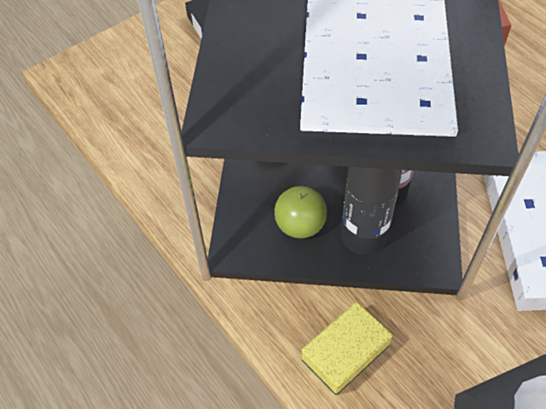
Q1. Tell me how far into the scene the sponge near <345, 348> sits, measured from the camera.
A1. 78.4 cm

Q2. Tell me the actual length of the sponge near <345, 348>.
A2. 9.5 cm

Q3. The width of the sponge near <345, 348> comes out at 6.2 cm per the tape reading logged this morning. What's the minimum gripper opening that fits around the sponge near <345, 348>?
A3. 6.2 cm

